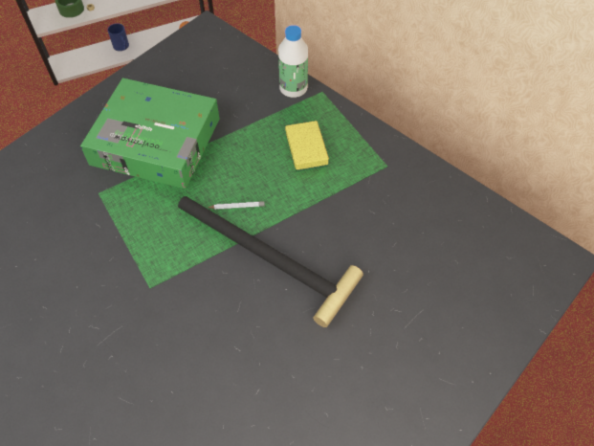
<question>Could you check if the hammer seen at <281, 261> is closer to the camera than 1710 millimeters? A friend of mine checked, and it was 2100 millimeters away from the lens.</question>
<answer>no</answer>
